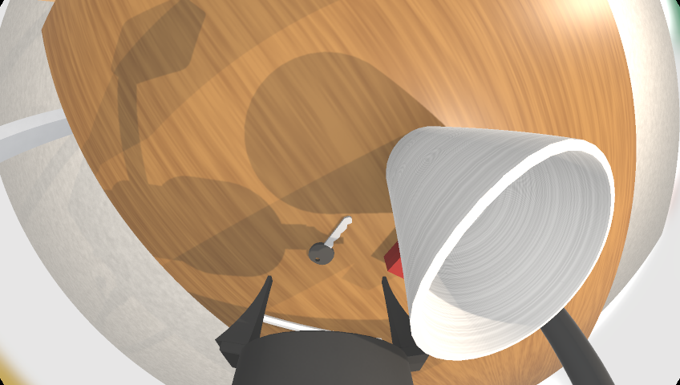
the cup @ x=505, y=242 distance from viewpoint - 11.1 cm
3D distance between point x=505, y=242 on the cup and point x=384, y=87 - 11.8 cm
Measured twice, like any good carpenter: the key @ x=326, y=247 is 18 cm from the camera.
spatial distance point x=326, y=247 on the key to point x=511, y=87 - 18.7 cm
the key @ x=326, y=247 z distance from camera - 18 cm
